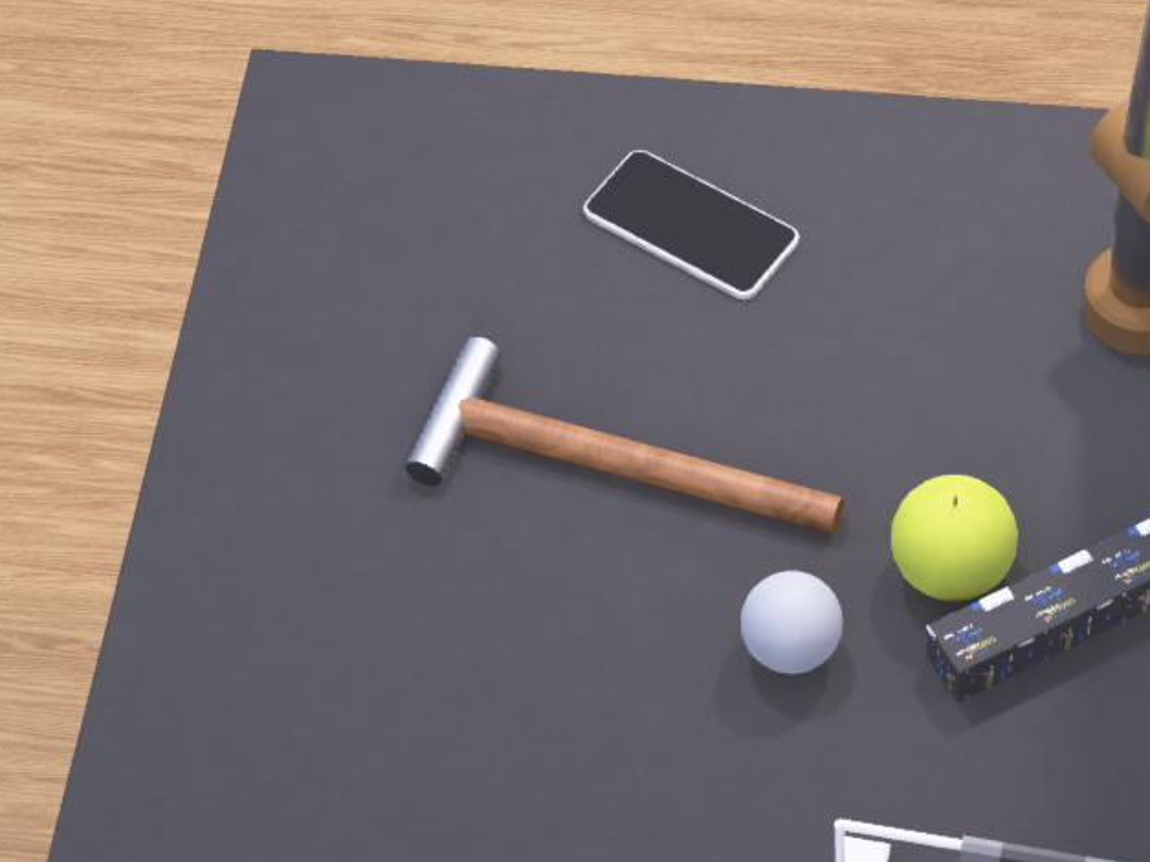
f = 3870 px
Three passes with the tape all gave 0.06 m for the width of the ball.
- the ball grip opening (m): 0.06
